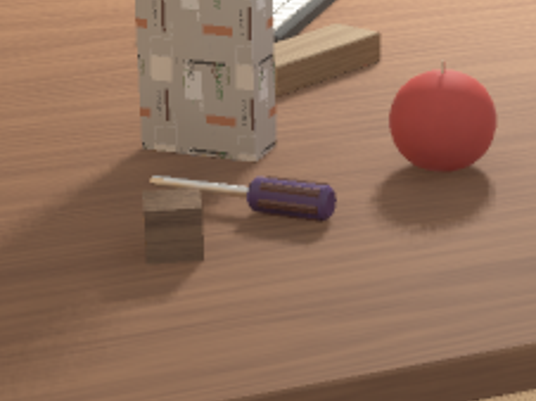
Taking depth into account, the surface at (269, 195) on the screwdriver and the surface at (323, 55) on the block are 318 mm apart.
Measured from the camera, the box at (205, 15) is 1307 mm away.
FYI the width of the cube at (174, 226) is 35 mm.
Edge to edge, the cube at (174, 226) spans 35 mm.
